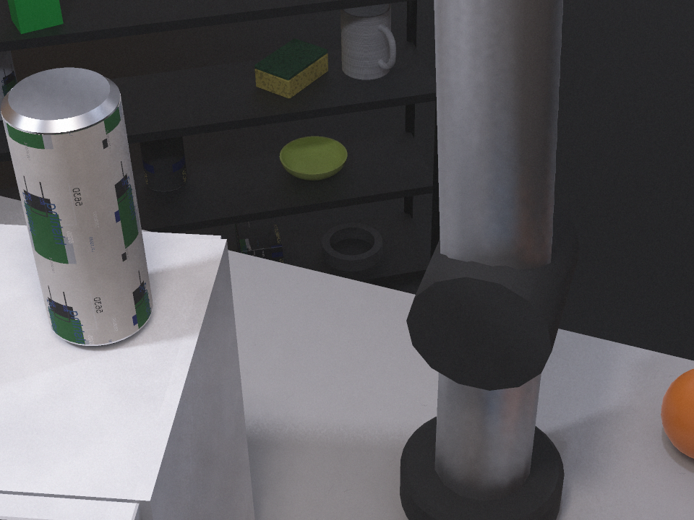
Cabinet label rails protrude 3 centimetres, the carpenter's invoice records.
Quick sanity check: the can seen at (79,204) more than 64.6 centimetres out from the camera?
No.
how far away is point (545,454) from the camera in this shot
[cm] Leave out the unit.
87.4
